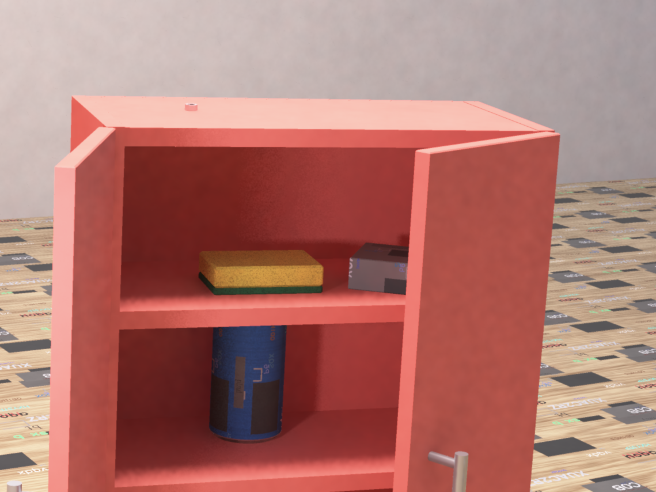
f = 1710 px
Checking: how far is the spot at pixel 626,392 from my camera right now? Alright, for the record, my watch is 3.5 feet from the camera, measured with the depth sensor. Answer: approximately 9.3 feet
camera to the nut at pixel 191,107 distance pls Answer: approximately 4.8 feet
